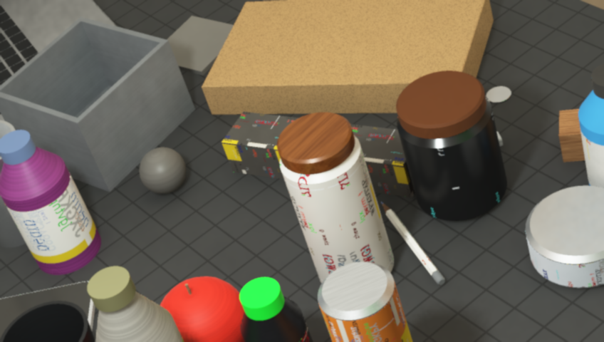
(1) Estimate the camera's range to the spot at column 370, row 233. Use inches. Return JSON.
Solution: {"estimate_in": 41.2}
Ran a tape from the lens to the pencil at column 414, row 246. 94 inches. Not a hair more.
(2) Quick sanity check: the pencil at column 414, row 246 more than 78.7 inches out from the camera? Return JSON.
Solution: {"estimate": true}
